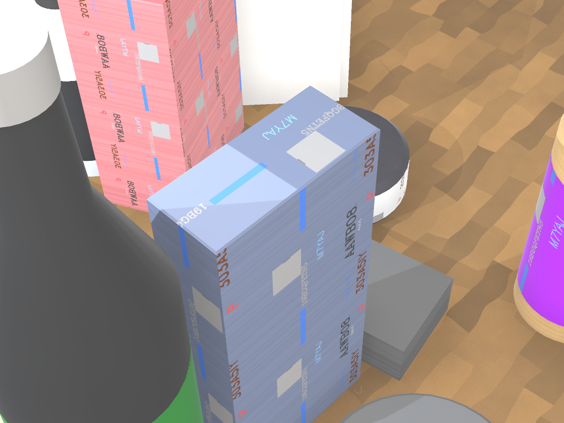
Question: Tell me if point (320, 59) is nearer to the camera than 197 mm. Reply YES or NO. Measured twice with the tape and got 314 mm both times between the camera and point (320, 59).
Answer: NO

